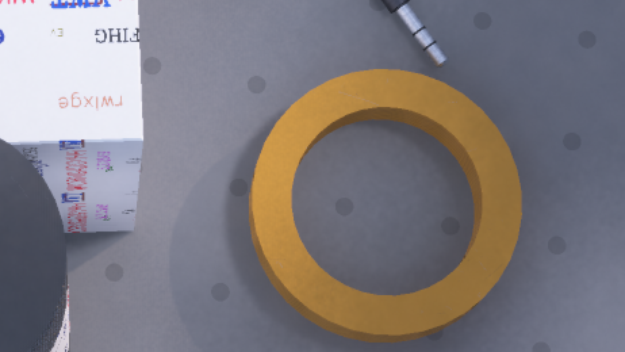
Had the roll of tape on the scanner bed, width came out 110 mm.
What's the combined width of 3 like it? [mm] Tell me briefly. Going by the figure you gave, it's 330 mm.
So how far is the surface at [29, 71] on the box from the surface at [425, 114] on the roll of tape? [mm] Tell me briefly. 228 mm
